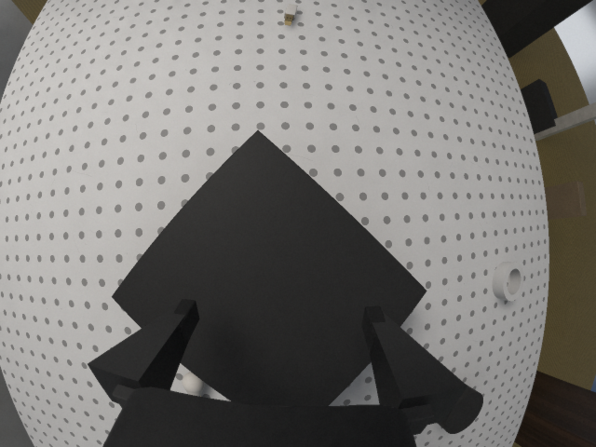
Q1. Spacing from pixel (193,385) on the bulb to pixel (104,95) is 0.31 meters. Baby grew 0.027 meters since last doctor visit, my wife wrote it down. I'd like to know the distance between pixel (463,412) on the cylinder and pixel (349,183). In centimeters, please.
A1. Around 30.5 cm

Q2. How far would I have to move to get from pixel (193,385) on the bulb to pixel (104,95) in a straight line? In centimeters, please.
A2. 31 cm

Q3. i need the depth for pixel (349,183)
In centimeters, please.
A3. Around 24.7 cm

